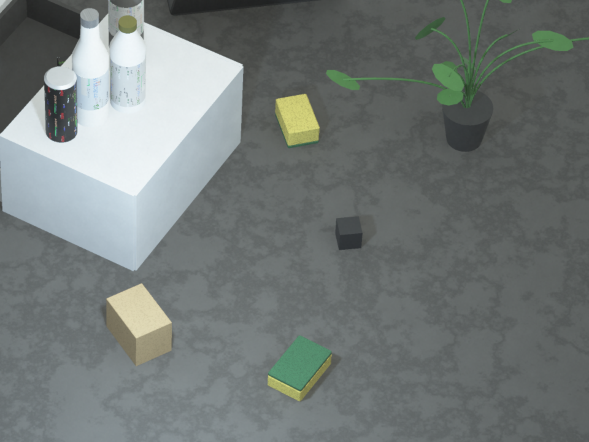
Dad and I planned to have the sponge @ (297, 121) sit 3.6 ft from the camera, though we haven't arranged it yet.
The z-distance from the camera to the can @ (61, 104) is 16.4 ft.
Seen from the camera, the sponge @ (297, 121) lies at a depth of 17.5 ft.
